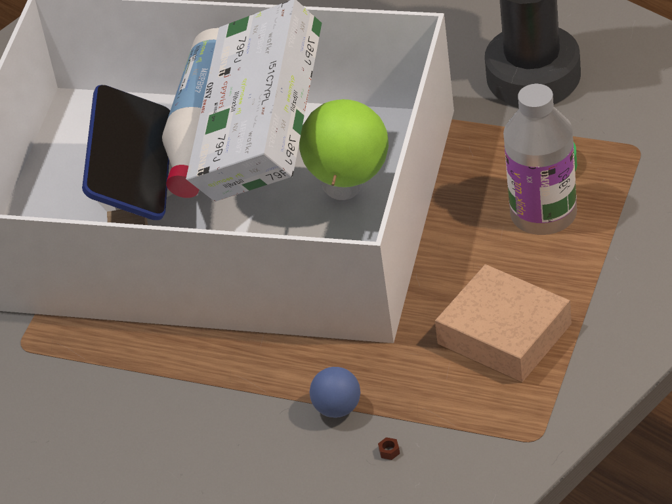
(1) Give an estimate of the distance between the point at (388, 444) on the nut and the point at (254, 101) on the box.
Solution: ~0.3 m
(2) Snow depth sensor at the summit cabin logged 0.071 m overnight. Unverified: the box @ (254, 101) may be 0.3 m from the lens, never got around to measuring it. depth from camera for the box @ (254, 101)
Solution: ~2.1 m
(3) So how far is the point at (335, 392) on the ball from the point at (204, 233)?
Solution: ~0.2 m
